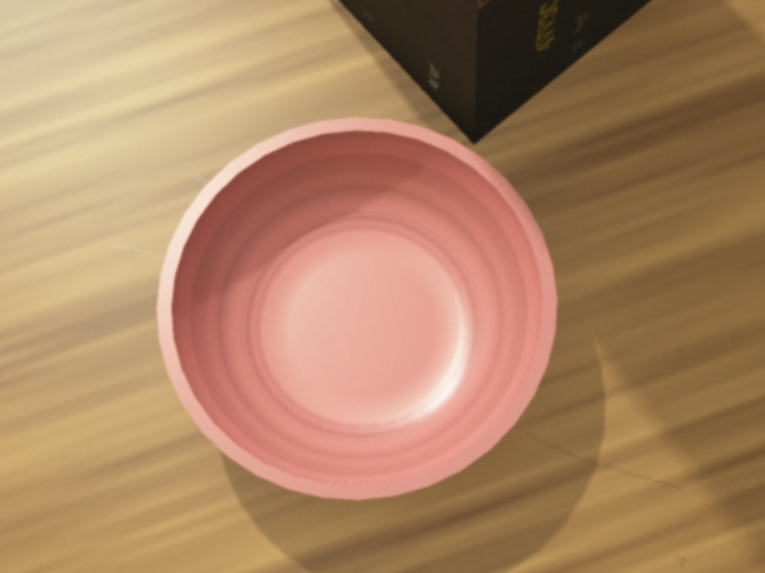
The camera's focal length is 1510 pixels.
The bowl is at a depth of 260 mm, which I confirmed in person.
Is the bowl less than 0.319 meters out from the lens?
Yep
